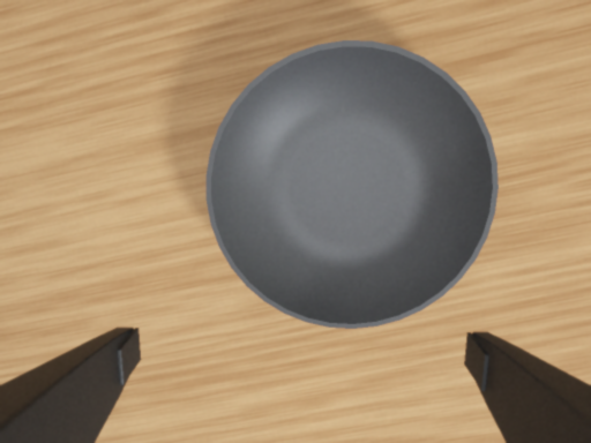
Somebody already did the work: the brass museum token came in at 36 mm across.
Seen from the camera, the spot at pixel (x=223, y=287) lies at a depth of 294 mm.
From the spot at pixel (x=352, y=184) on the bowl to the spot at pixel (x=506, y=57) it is 112 mm.
